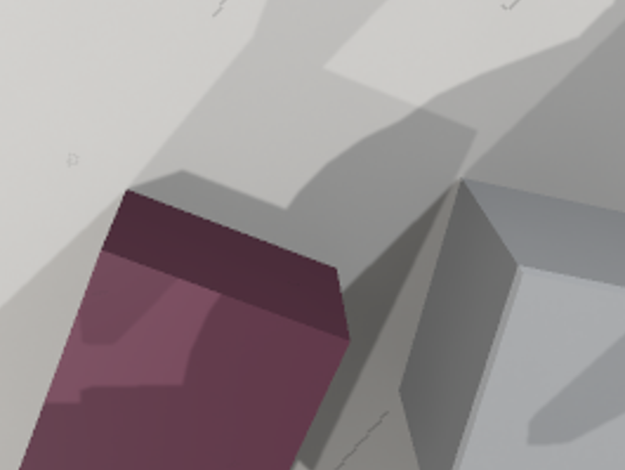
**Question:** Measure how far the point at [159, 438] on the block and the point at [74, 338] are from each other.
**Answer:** Somewhere around 0.8 inches.

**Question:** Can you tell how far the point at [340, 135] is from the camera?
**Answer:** Roughly 6.3 inches.

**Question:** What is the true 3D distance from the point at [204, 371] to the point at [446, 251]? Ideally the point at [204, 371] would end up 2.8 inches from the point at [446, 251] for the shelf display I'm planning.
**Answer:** ~1.8 inches

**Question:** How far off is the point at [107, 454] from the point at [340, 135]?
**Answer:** Looks like 2.4 inches.

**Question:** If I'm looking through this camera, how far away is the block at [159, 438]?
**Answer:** About 5.7 inches.

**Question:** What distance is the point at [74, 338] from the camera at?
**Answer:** Its depth is about 5.5 inches.

